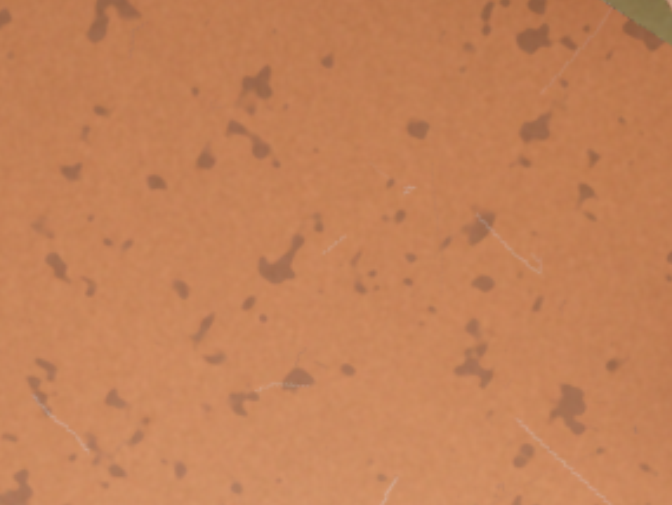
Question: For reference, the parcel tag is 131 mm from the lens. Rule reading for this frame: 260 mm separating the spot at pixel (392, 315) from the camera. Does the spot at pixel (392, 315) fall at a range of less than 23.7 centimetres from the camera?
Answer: no

